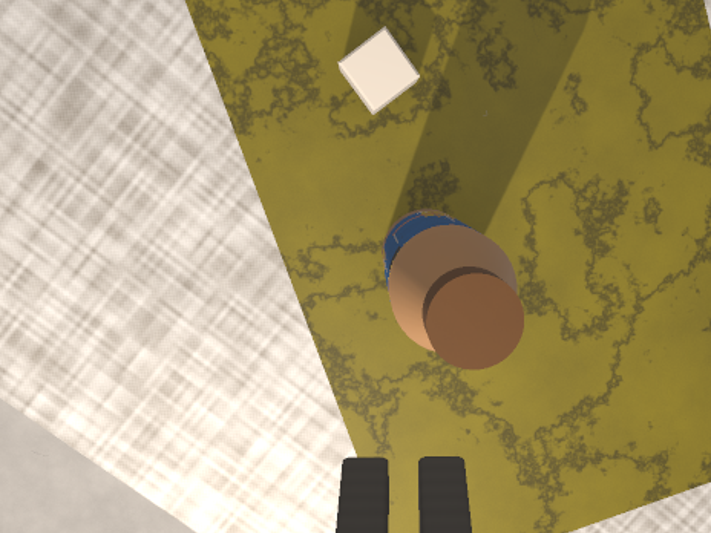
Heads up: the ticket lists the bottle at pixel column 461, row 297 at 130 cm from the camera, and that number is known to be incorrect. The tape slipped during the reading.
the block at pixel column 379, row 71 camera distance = 29.2 cm
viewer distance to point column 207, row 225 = 33.2 cm
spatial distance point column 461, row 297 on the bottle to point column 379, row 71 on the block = 14.8 cm
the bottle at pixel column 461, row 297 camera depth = 18.5 cm
